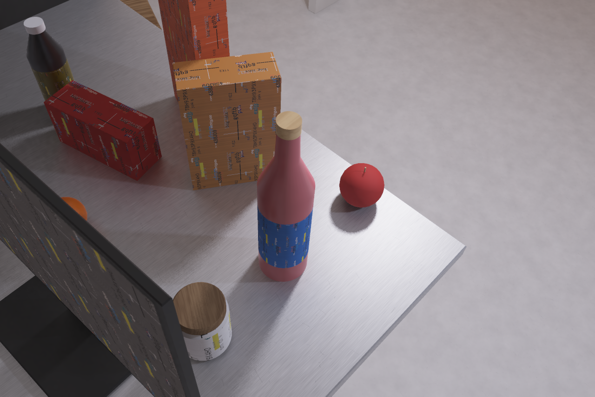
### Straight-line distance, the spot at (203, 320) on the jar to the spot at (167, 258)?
The segment joining the spot at (203, 320) on the jar and the spot at (167, 258) has a length of 194 millimeters.

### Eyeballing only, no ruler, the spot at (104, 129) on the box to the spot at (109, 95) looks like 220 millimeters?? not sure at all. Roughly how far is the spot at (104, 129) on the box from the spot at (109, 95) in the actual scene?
The direct distance between the spot at (104, 129) on the box and the spot at (109, 95) works out to 217 millimeters.

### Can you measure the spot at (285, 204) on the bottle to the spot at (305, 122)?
The segment joining the spot at (285, 204) on the bottle and the spot at (305, 122) has a length of 1469 millimeters.

